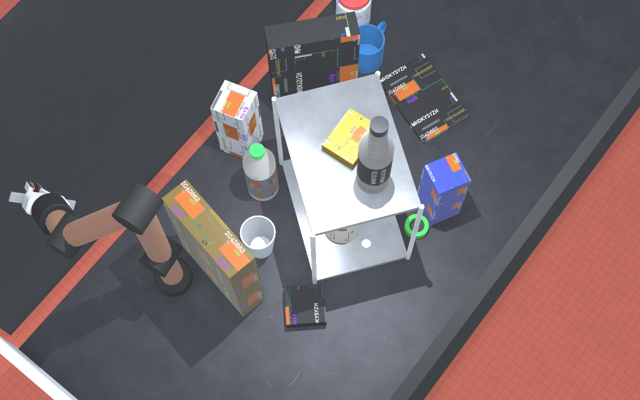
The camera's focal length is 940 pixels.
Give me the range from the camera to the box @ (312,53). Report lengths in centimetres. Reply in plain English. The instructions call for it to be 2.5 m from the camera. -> It's roughly 188 centimetres from the lens.
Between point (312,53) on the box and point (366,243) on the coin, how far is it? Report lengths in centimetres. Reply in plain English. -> Around 41 centimetres, point to point.
